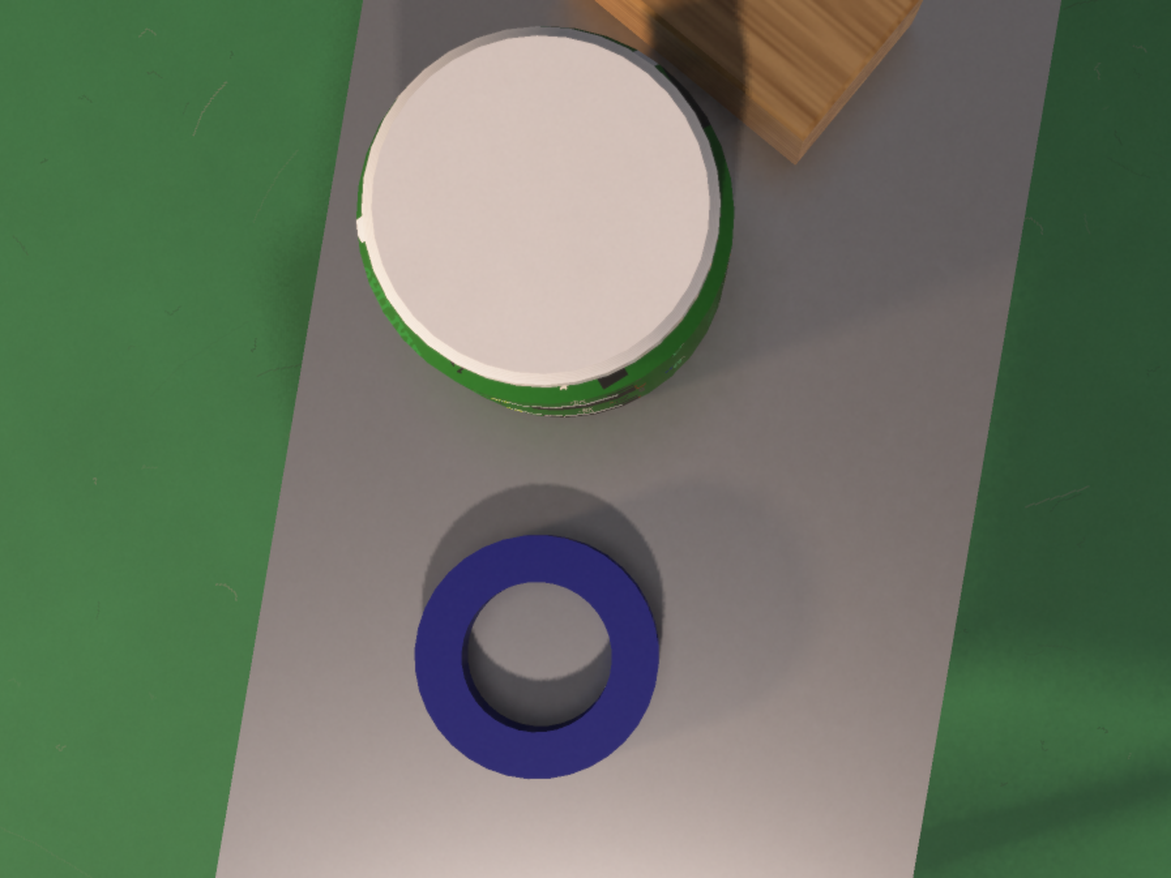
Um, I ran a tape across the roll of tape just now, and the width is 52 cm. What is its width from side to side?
52 cm can't be right. It looks like about 52 mm.
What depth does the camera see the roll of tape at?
659 mm
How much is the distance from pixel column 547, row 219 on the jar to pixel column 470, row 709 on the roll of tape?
135 mm
